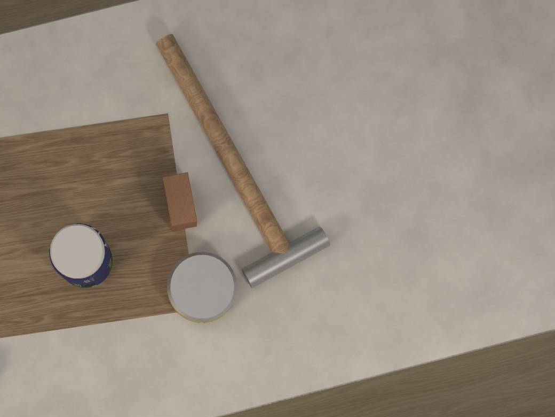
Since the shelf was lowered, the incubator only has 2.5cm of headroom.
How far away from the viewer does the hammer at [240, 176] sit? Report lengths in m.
Approx. 1.57 m

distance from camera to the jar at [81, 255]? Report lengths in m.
Approx. 1.45 m

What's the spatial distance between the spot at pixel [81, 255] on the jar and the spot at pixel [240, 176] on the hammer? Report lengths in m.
Approx. 0.24 m

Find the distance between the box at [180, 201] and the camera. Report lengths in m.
Approx. 1.54 m

